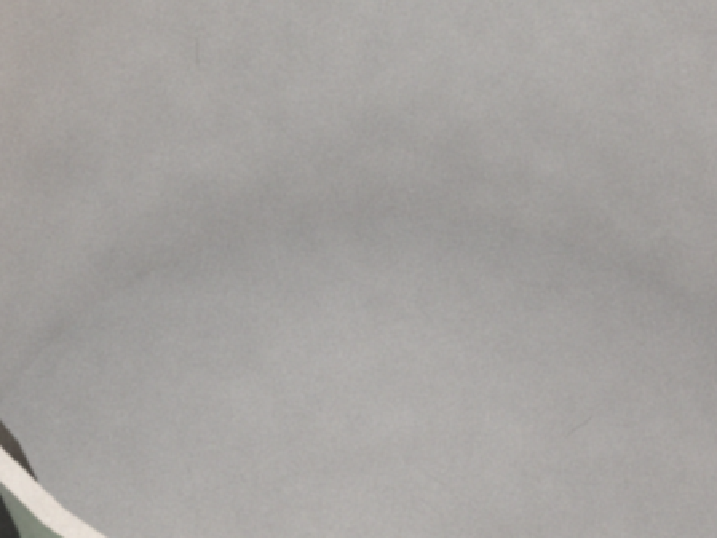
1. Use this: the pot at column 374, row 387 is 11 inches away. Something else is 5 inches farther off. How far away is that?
16 inches
